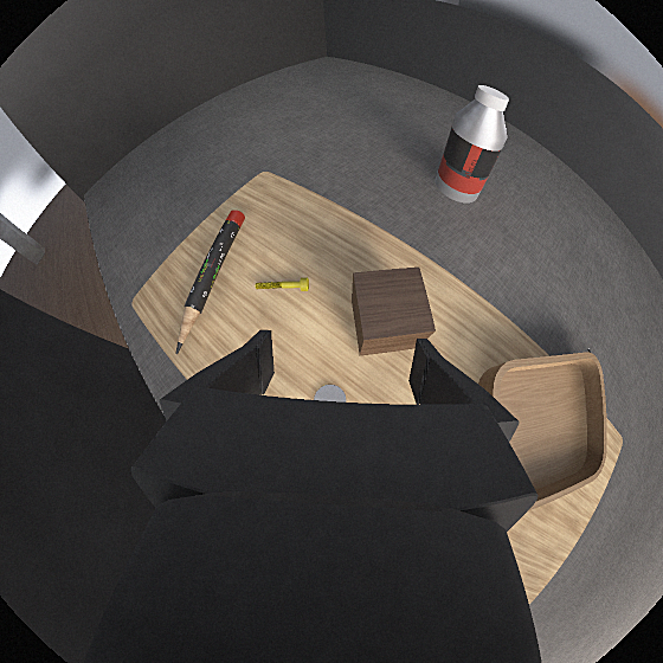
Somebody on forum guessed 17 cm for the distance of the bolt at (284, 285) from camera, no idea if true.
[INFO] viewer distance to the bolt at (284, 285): 21 cm
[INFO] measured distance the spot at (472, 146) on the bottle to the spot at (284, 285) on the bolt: 22 cm
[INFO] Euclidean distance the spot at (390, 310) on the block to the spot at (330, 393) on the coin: 8 cm
